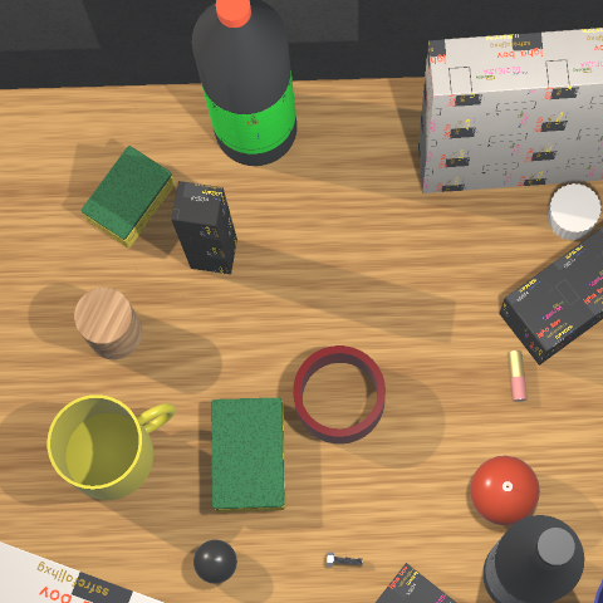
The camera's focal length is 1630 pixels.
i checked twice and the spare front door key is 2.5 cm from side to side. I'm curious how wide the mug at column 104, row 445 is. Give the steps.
Depth ≈ 158.5 cm
Edges: (48, 441), (152, 453)
Apparent span = sqrt((152 - 48)^2 + (453 - 441)^2) = 105 px
Actual span = depth * apparent span / focal length = 158.5 * 105 / 1630 = 10.2 cm
